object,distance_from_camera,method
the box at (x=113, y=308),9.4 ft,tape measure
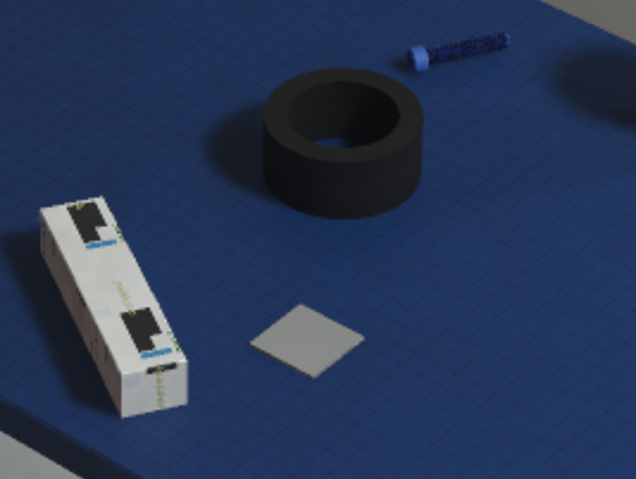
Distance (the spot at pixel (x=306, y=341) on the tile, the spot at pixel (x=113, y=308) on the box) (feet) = 0.5
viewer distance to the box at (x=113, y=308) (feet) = 9.4
